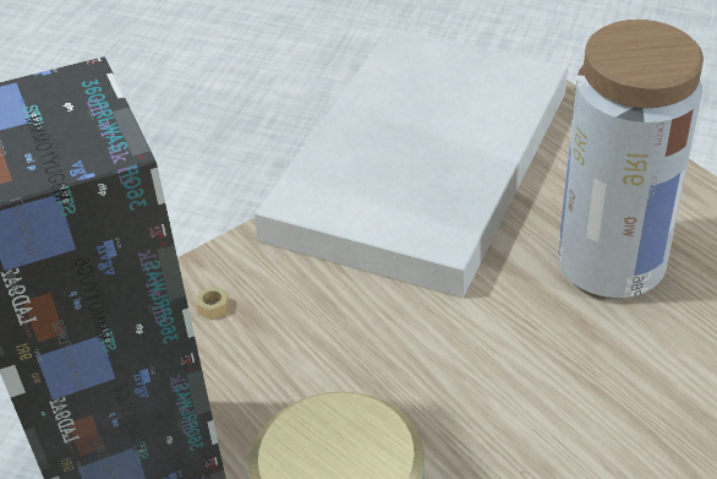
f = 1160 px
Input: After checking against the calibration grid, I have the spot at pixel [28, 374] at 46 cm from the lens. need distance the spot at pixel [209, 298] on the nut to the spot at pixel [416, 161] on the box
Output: 15.3 cm
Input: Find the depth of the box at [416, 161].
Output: 71.4 cm
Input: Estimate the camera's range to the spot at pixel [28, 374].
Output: 46 cm
